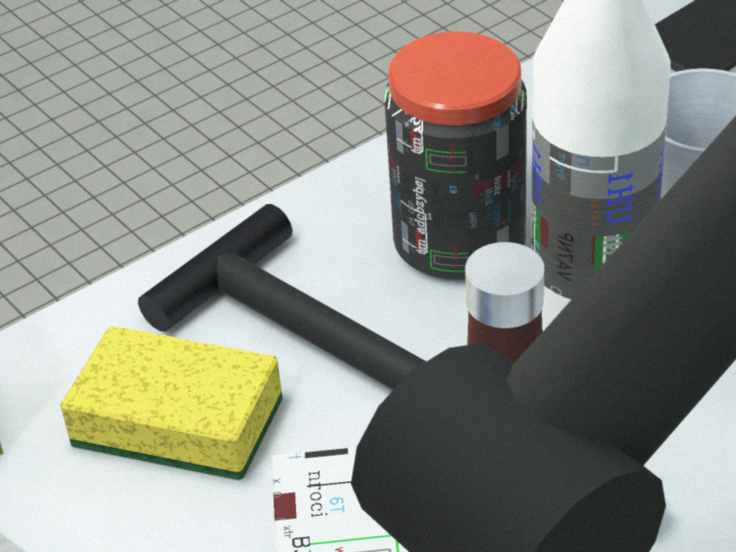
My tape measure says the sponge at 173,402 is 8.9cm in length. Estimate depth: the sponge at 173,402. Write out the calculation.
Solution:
Actual size: about 8.9 cm (given)
Endpoints: (74, 381), (271, 421)
Size in the image = sqrt((271 - 74)^2 + (421 - 381)^2) = 201 px
Focal length: about 1700 px
Distance from the camera = focal length * actual size / size in the image = 1700 * 8.9 / 201 = 75.3 cm
